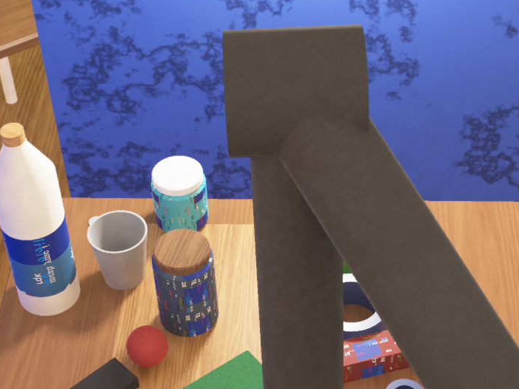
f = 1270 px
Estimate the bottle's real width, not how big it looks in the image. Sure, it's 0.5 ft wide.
0.5 ft
